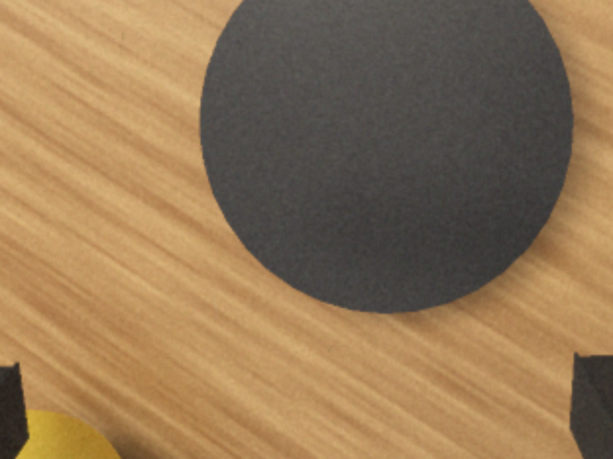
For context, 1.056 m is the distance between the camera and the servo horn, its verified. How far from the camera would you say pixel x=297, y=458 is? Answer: 0.219 m, roughly.
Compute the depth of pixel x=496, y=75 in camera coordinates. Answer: It's roughly 0.182 m from the lens.
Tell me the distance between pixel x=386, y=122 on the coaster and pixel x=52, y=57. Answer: It comes to 0.099 m.
